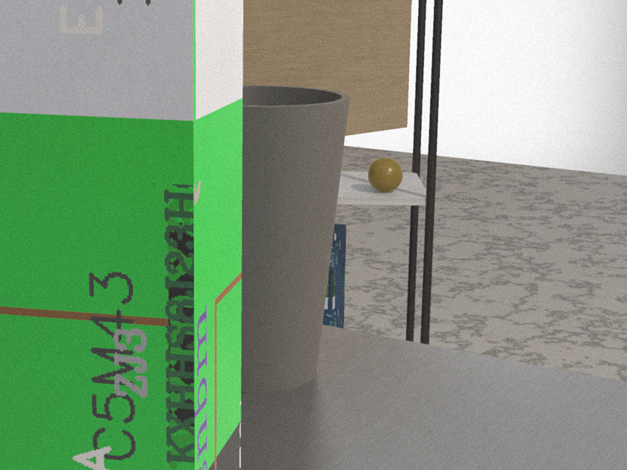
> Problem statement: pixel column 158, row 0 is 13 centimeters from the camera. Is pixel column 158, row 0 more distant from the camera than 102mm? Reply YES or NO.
YES
